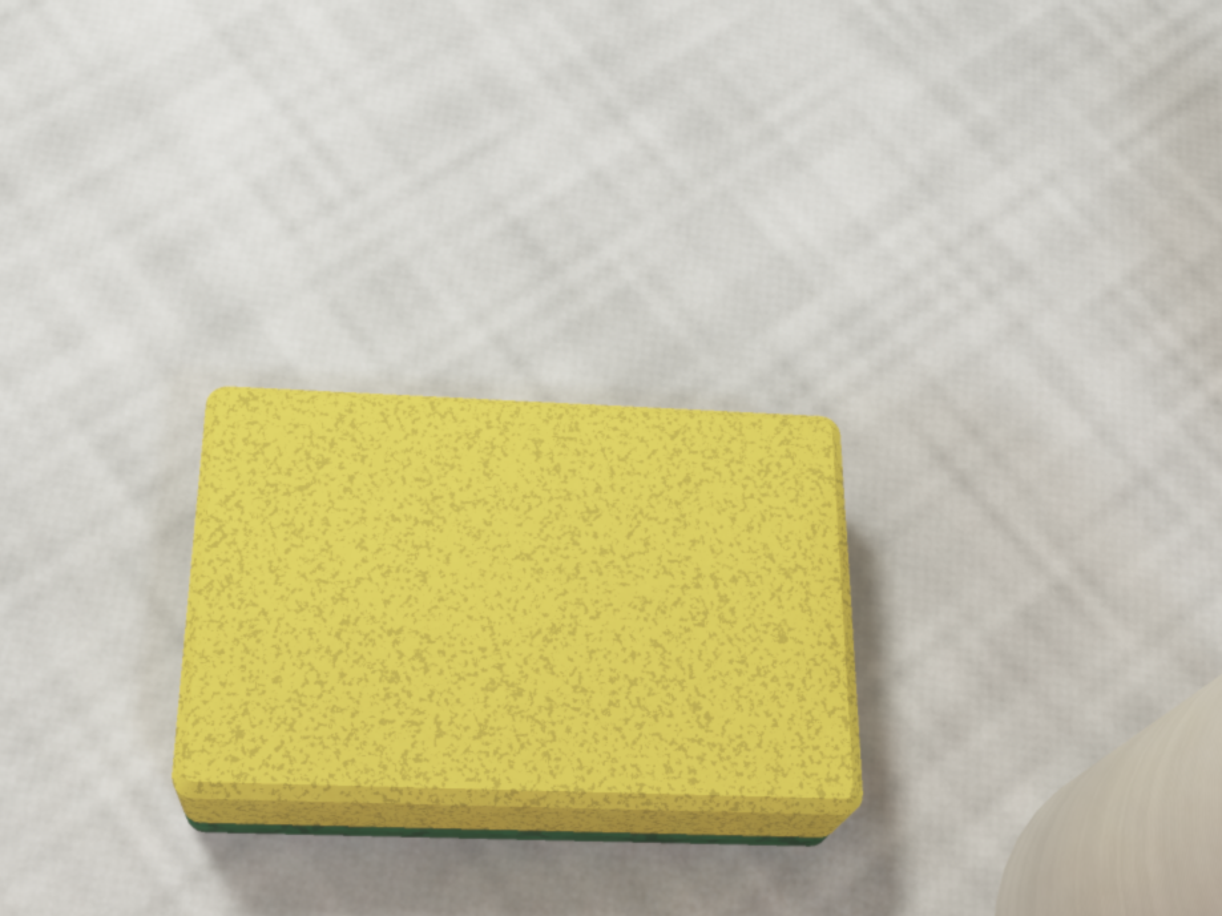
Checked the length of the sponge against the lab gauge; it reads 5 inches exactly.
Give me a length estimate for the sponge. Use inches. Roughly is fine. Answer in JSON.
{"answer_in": 5}
